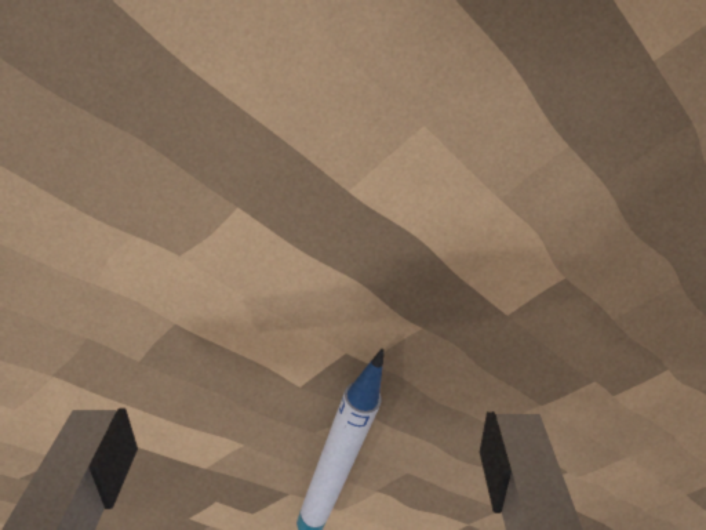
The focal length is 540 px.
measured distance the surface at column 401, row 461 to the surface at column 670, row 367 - 10cm
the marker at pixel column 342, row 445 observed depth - 17cm
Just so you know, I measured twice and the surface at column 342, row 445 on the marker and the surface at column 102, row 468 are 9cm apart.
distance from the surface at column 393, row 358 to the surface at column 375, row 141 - 8cm
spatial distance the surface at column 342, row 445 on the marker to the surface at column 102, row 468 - 9cm
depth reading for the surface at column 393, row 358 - 17cm
